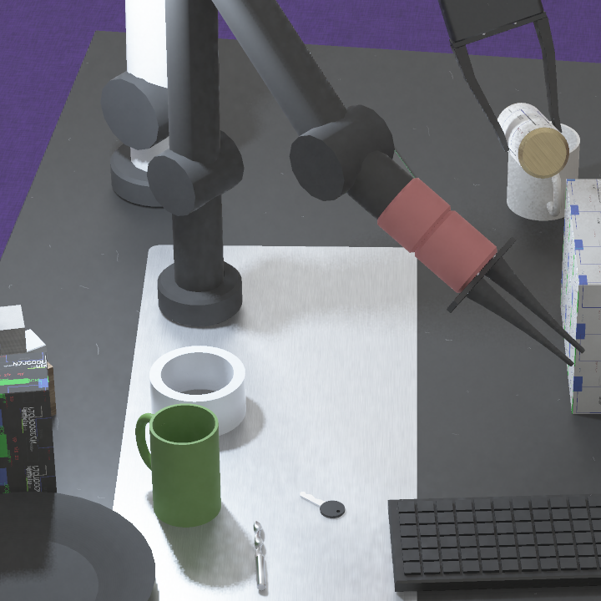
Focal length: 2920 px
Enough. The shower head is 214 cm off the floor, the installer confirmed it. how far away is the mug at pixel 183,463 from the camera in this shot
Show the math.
Real size ≈ 7.1 cm
Edge pixels: (148, 466), (219, 464)
Apparent size = √((219 - 148)² + (466 - 464)²) = 71 px
Depth = focal length × real size / apparent size = 2920 × 7.1 / 71 = 292.0 cm
